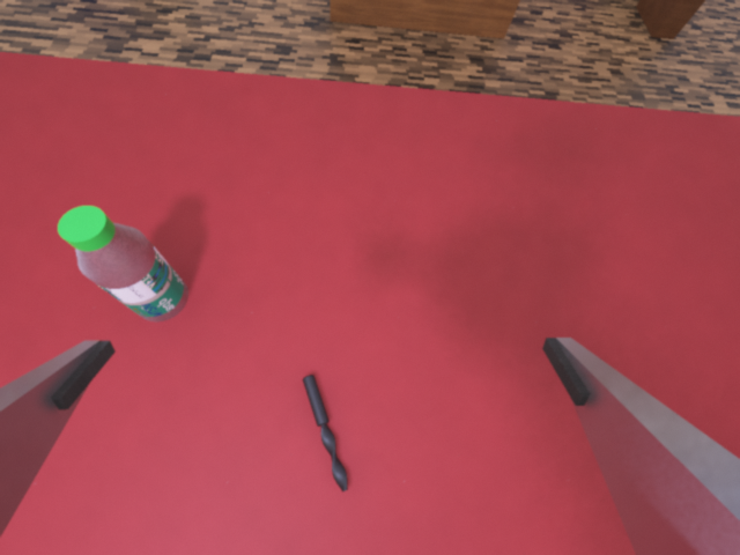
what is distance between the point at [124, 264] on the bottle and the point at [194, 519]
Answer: 214 millimetres
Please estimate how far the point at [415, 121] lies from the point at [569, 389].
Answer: 506 millimetres
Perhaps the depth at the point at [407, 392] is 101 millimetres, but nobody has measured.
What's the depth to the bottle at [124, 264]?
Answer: 284 millimetres
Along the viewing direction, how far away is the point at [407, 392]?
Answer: 366 millimetres
